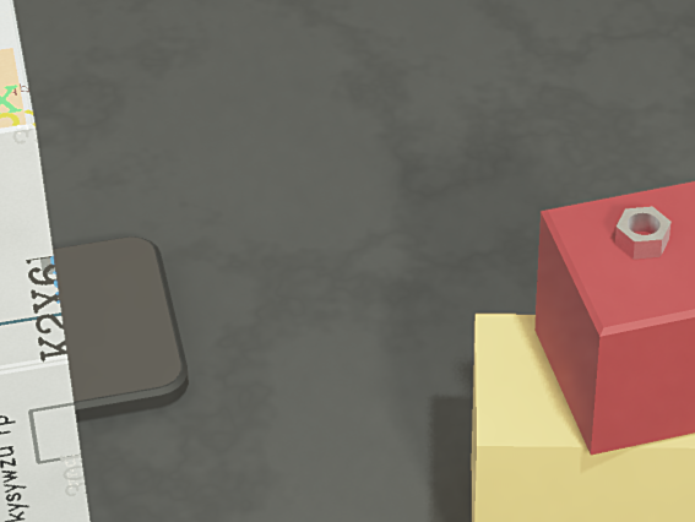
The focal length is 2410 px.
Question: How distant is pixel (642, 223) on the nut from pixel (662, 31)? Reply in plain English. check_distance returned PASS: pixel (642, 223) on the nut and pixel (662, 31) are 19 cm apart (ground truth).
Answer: The answer is 19 cm.

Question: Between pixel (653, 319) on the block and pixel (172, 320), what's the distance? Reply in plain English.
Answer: I get 14.9 cm.

